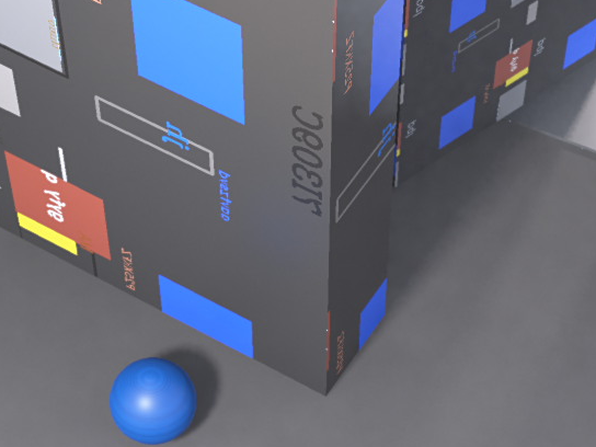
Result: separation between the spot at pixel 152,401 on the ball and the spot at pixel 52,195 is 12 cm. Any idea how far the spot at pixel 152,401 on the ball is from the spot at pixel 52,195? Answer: 12 cm
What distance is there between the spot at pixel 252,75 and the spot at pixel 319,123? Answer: About 3.3 cm
